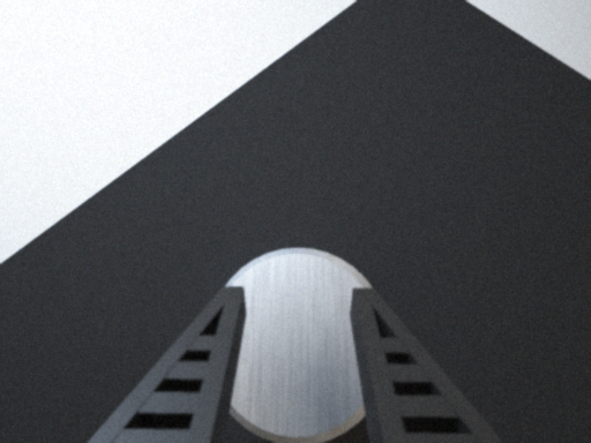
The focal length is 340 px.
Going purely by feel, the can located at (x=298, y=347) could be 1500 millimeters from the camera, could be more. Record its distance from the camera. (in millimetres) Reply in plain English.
Depth: 152 millimeters.
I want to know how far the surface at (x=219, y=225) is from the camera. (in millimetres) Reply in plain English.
The camera is 214 millimeters from the surface at (x=219, y=225).
